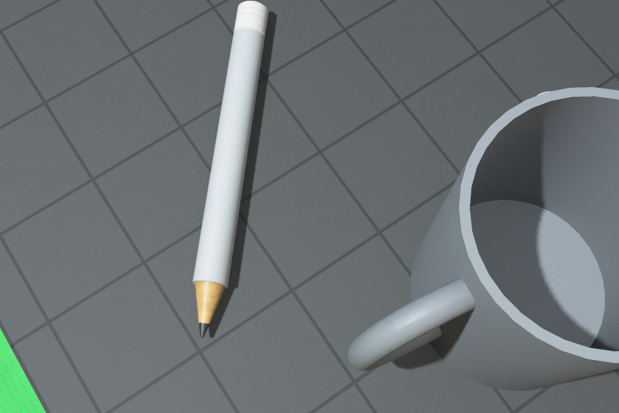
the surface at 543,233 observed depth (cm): 29.4
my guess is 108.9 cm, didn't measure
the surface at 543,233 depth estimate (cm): 29.4
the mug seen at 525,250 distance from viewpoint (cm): 29.2
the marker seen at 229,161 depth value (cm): 29.3
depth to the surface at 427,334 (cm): 25.7
